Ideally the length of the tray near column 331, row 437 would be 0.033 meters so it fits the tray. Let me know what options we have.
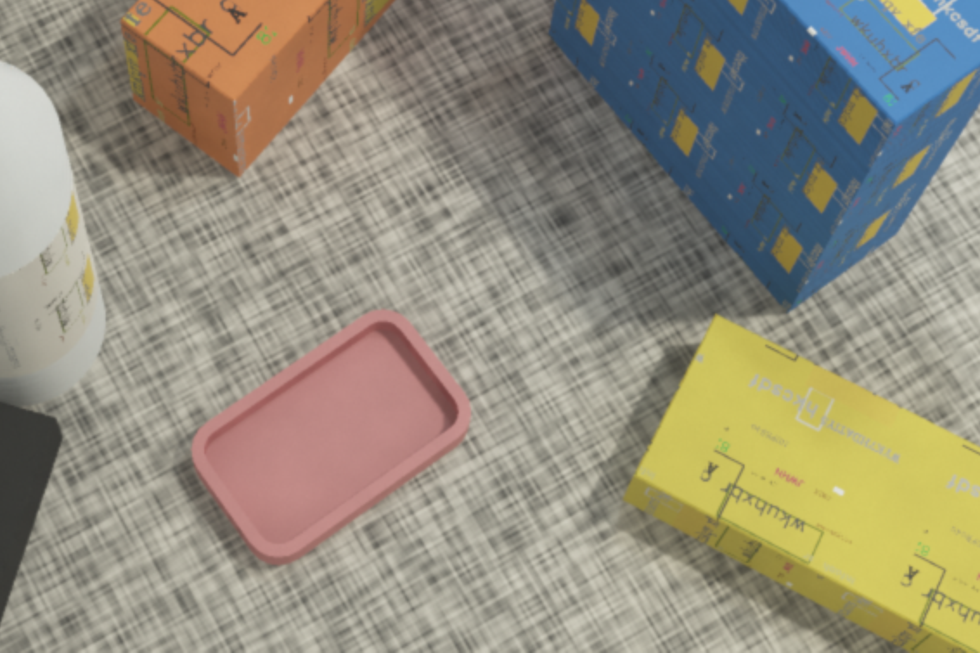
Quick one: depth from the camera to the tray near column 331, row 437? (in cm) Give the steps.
Real size ≈ 11.1 cm
Edges: (224, 510), (437, 359)
Size in the image = sqrt((437 - 224)^2 + (510 - 359)^2) = 261 px
Focal length ≈ 2210 px
Distance = focal length * real size / size in the image = 2210 * 11.1 / 261 = 94.0 cm
